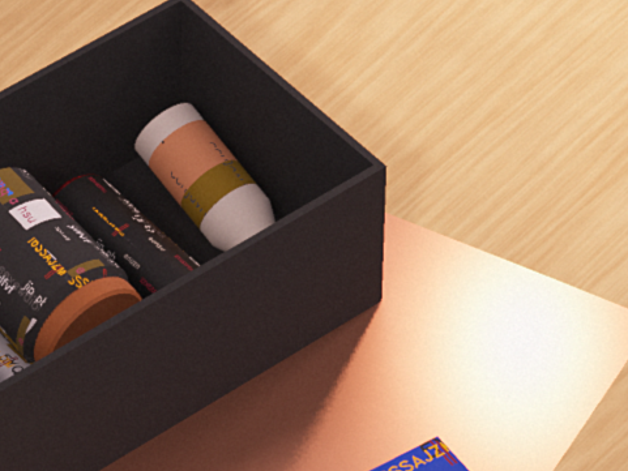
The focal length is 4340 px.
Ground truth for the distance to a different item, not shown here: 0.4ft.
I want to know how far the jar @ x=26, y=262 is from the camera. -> 8.5ft
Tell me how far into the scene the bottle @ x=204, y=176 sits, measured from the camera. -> 8.9ft
